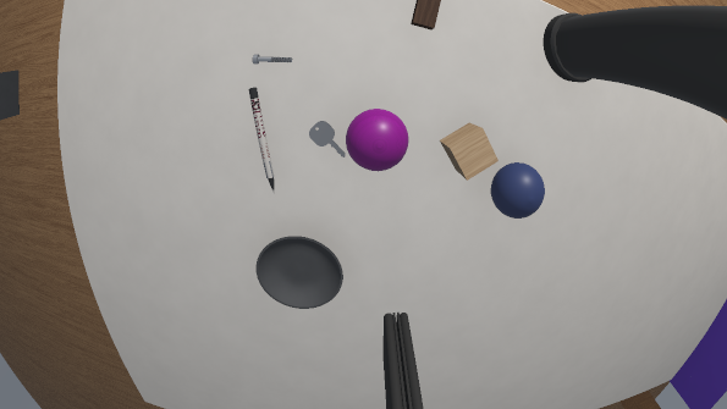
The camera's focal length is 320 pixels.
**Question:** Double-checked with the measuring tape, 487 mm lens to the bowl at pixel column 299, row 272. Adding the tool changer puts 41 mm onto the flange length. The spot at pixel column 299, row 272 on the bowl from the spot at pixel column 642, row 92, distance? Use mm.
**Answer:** about 683 mm

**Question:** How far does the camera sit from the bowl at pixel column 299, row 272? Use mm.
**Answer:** 487 mm

